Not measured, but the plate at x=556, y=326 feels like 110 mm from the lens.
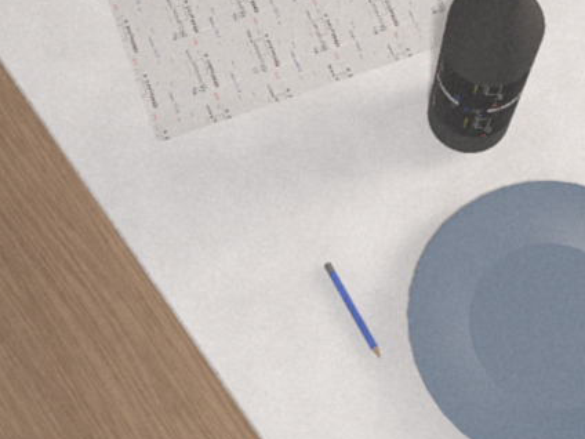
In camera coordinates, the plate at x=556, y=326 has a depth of 1044 mm.
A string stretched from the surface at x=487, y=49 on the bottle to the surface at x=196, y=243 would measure 323 mm.
